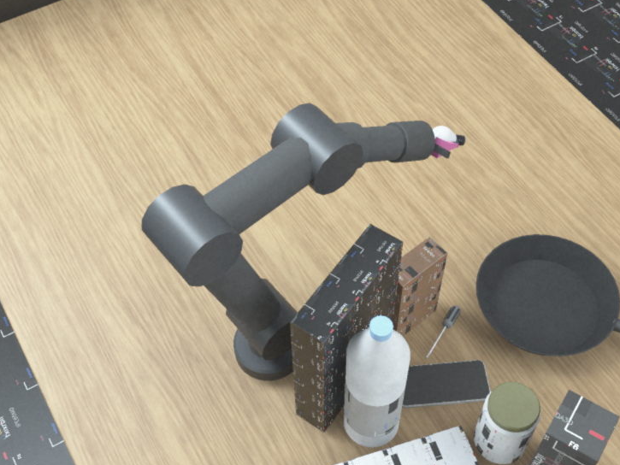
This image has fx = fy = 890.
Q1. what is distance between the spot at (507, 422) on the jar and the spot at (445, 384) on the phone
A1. 18.7 cm.

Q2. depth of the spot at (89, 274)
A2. 159.6 cm.

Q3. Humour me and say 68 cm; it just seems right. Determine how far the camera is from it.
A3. 159.6 cm.

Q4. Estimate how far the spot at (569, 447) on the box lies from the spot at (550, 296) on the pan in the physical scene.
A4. 40.3 cm.

